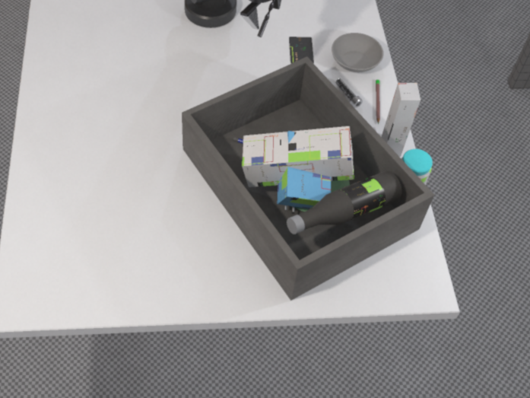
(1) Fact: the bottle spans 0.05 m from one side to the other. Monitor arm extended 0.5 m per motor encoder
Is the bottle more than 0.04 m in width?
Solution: Yes
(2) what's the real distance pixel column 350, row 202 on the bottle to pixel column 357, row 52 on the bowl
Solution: Approx. 0.44 m
